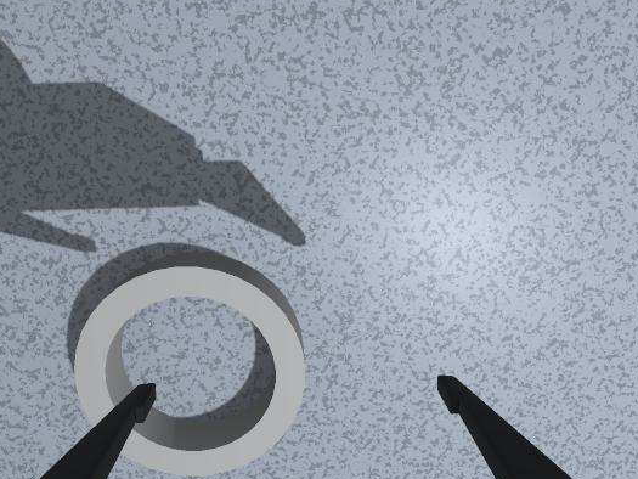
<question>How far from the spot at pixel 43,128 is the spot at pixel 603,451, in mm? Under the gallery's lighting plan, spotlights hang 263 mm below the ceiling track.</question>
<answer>They're about 323 mm apart.</answer>
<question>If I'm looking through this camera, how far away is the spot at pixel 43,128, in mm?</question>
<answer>It's about 228 mm away.</answer>
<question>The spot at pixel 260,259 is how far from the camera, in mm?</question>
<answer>I'd say 248 mm.</answer>
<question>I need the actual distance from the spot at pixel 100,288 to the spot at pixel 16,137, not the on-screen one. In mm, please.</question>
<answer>They're about 77 mm apart.</answer>
